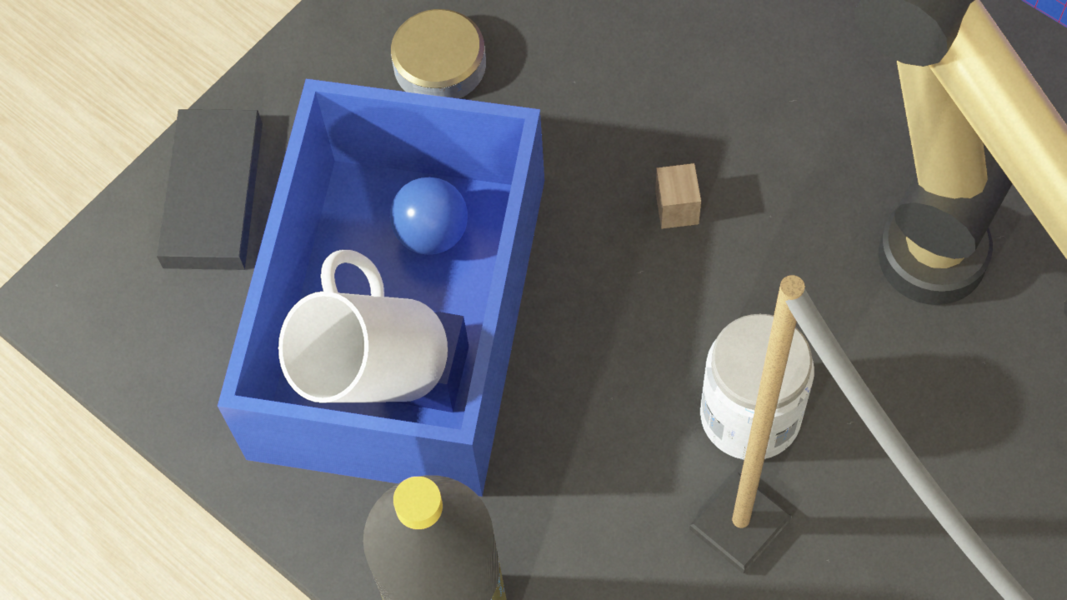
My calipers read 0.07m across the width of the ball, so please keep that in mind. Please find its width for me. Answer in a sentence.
In reality, the ball is 0.07m wide.
